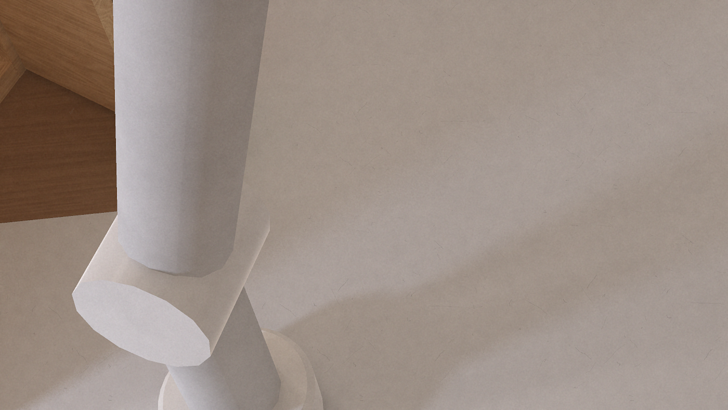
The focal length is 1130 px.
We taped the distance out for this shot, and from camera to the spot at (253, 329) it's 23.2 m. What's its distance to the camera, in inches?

It looks closer to 23.2 inches, so I'd double-check that 23.2 m.

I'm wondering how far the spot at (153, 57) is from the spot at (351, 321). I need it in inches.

13.8 inches

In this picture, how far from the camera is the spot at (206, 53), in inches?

15.1 inches

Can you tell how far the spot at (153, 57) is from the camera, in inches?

15.1 inches

